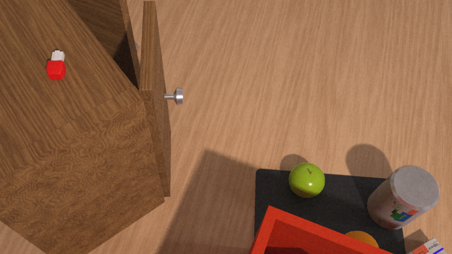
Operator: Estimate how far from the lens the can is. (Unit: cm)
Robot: 64.1 centimetres
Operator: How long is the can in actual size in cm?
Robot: 12 centimetres
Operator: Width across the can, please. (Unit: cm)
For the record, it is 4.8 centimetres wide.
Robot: 4.8 centimetres
